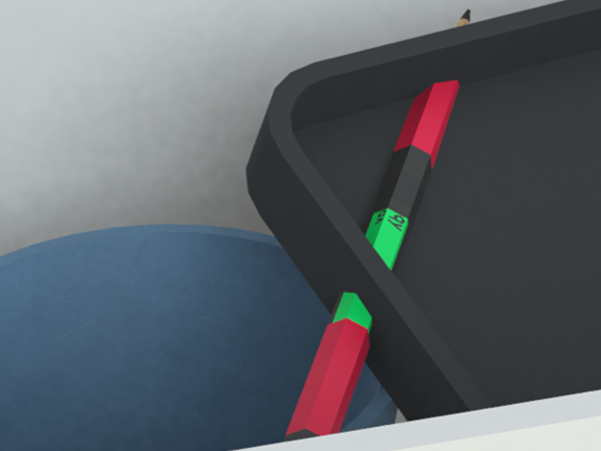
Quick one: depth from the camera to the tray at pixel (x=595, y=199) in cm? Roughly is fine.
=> 46 centimeters
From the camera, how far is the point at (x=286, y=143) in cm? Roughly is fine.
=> 42 centimeters
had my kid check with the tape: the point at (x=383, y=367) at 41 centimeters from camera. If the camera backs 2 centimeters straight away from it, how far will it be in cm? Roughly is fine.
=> 43 centimeters
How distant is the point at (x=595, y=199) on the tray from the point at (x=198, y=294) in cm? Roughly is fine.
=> 8 centimeters
